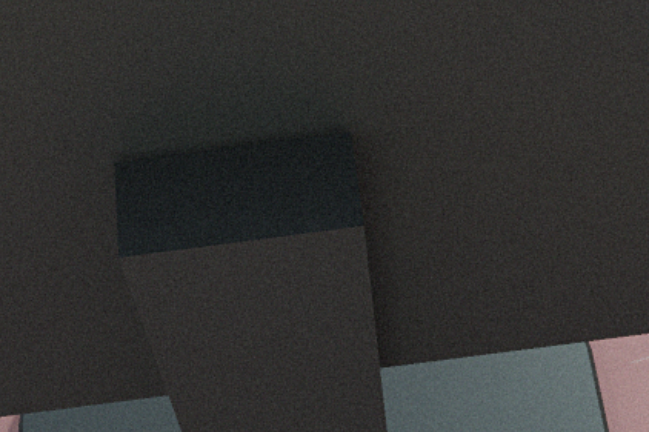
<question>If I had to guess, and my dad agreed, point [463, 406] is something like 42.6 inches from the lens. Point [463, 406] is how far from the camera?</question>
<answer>25.9 inches from the camera.</answer>
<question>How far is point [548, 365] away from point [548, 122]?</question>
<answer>Around 10.6 inches.</answer>
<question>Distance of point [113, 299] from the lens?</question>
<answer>I'd estimate 18.1 inches.</answer>
